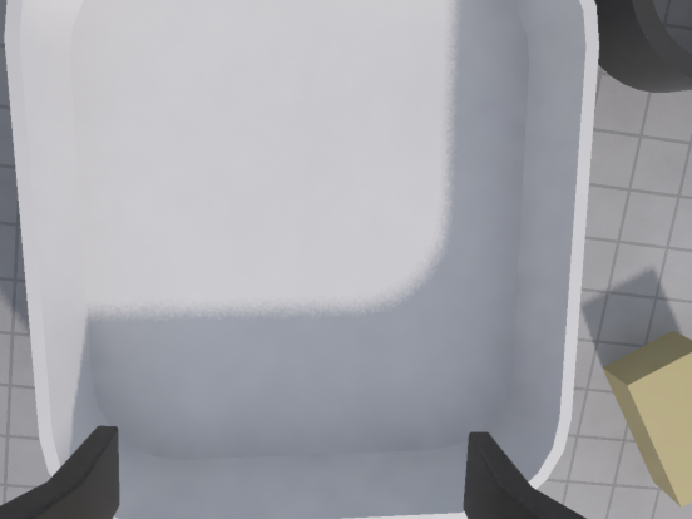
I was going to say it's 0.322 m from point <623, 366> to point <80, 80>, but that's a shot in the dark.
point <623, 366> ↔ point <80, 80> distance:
0.299 m.
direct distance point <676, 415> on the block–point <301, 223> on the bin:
0.209 m.
